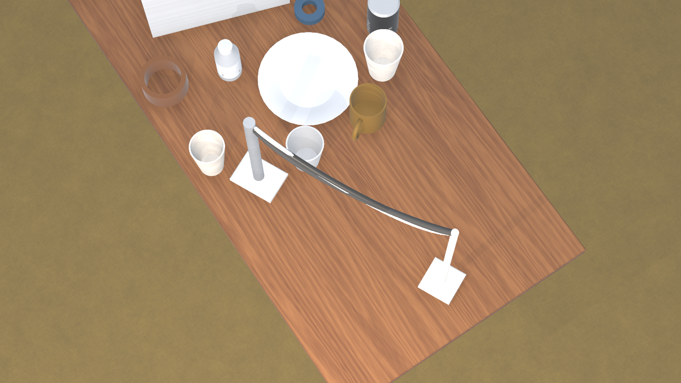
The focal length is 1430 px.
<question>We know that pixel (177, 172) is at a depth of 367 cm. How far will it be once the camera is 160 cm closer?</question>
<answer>207 cm</answer>
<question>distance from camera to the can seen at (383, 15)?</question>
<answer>276 cm</answer>
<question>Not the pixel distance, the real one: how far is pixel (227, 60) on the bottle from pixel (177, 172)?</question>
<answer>96 cm</answer>
